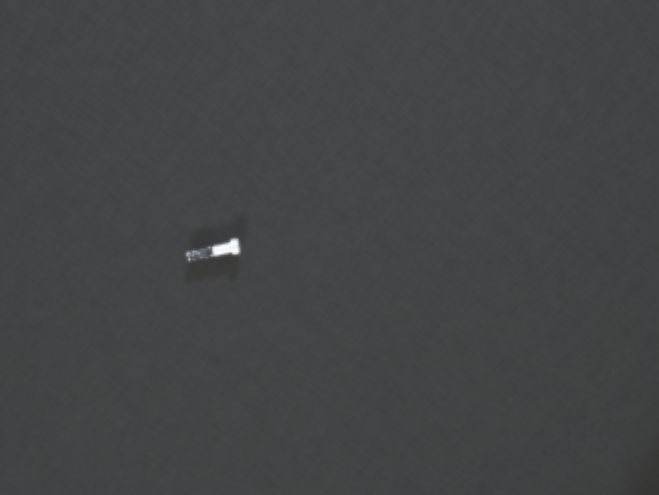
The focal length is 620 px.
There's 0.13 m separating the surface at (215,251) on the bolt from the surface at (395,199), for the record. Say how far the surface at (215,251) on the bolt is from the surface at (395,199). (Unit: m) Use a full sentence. Measured point to point, the surface at (215,251) on the bolt and the surface at (395,199) are 0.13 m apart.
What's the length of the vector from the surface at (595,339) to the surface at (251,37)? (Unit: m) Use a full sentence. A string stretched from the surface at (595,339) to the surface at (251,37) would measure 0.332 m.
